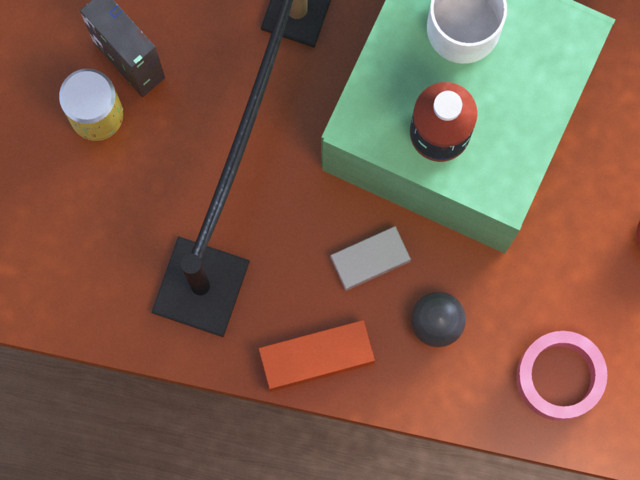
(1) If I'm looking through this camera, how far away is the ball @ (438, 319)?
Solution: 275 cm
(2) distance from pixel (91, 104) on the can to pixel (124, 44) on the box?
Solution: 9 cm
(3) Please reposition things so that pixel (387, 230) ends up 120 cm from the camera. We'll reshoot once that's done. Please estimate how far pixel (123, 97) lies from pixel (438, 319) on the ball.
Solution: 48 cm
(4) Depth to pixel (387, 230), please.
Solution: 280 cm
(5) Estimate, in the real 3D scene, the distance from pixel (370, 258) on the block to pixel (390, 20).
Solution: 31 cm
